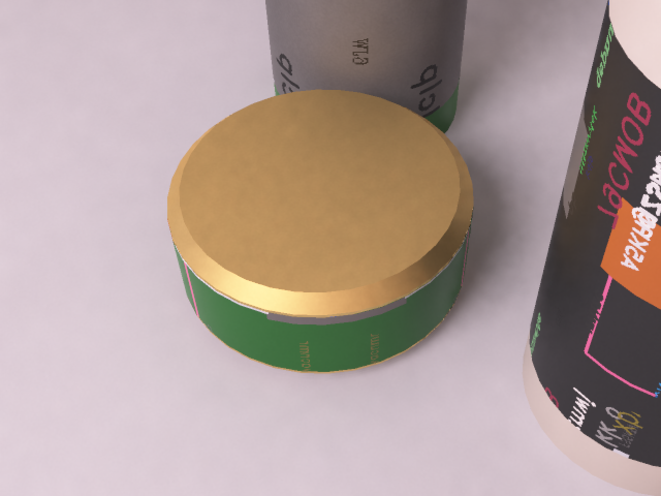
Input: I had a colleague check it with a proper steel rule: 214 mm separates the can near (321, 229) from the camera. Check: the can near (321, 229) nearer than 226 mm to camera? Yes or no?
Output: Yes
